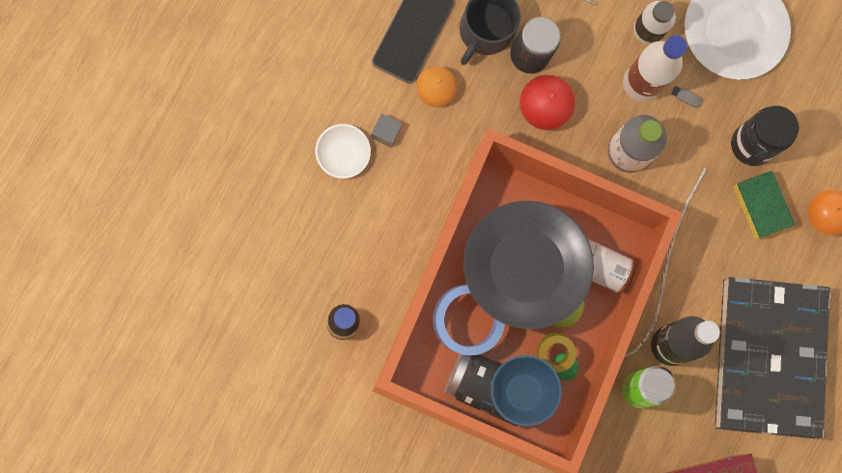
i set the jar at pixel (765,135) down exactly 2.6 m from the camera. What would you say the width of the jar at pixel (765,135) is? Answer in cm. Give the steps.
Distance from the camera = 260.0 cm (given)
Opposite edges: (752, 116), (777, 154)
Apparent span = √((777 - 752)² + (154 - 116)²) = 45 px
Focal length ≈ 1800 px
Real span = distance from the camera × apparent span / focal length = 260.0 × 45 / 1800 = 6.5 cm
